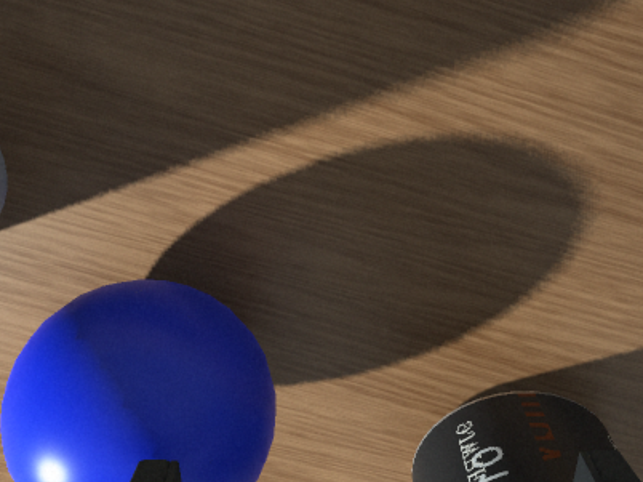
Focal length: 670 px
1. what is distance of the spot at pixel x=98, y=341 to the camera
It's 5.7 inches away.
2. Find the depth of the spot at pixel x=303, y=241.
7.3 inches or so.
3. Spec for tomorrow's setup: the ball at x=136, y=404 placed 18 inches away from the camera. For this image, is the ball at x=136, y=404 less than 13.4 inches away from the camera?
Yes
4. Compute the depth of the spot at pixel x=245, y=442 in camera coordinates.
6 inches, roughly.
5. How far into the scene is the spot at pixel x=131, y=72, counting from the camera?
Its depth is about 6.5 inches.
